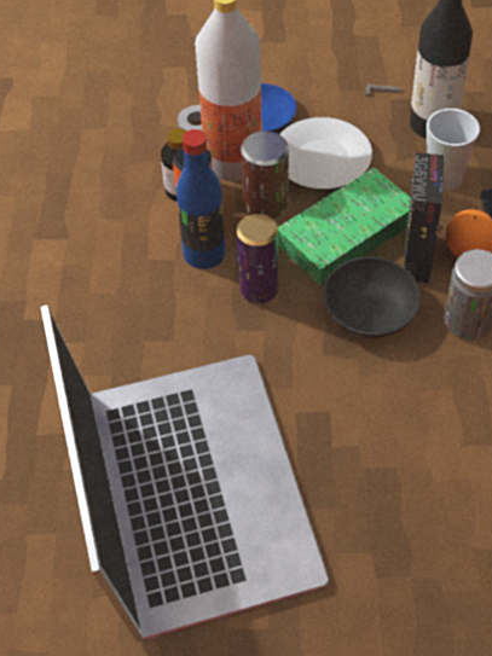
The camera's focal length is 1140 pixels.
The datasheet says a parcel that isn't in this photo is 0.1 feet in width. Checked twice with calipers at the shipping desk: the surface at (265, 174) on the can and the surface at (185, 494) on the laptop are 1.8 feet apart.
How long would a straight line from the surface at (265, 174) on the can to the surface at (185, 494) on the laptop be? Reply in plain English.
Straight line: 1.8 feet.
